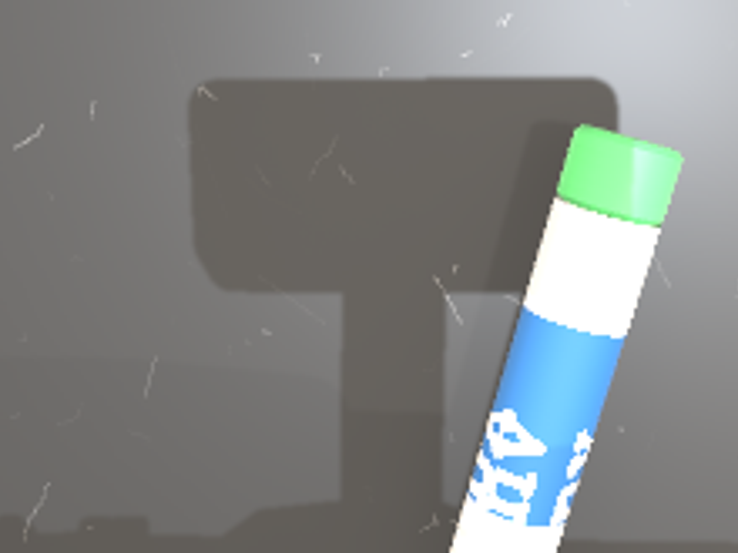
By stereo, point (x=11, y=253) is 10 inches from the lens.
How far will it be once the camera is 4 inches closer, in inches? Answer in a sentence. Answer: That would be 6 inches.
